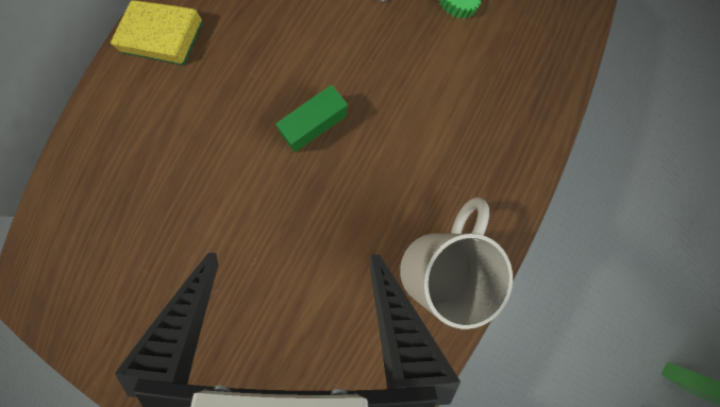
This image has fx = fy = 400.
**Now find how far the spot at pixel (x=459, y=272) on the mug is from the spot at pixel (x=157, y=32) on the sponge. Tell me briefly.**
Looks like 41.7 cm.

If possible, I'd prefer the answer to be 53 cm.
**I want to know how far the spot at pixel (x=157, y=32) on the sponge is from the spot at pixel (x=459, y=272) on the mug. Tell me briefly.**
It's about 41.7 cm.

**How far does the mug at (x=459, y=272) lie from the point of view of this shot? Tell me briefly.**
The mug at (x=459, y=272) sits about 40.4 cm away.

